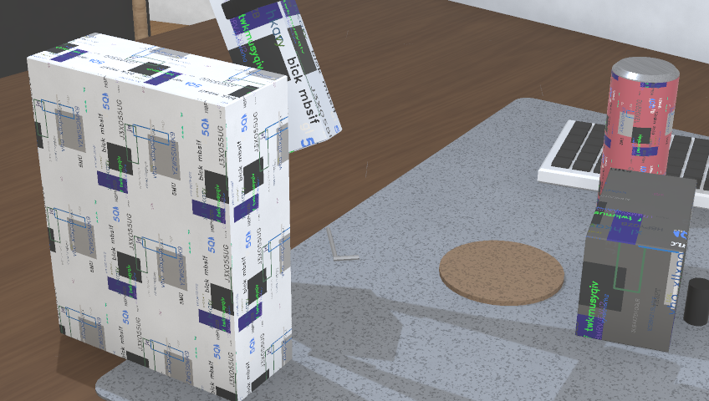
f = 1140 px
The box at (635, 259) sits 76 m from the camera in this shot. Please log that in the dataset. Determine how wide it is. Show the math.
76 m can't be right, so I'll go by the picture.
Distance from the camera ≈ 76.3 cm
Endpoints: (584, 251), (683, 266)
Apparent size = sqrt((683 - 584)^2 + (266 - 251)^2) = 100 px
Actual size = distance from the camera * apparent size / focal length = 76.3 * 100 / 1140 = 6.7 cm
